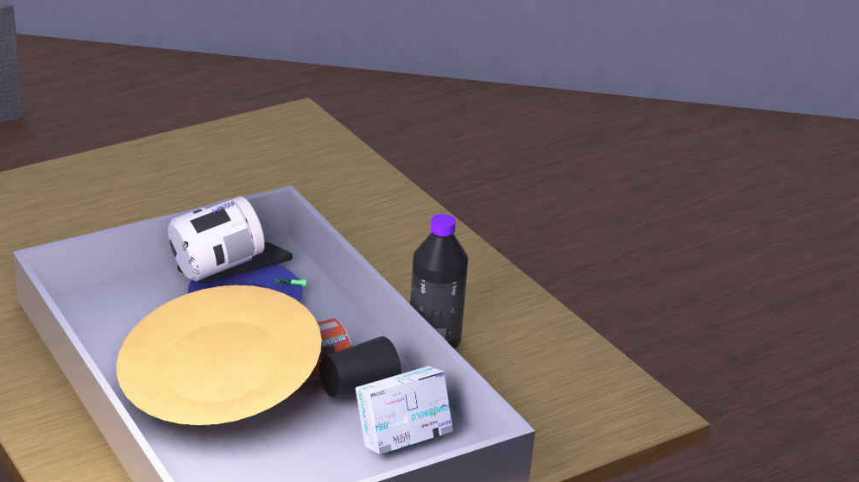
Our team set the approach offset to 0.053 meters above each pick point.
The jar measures 0.08 meters across.
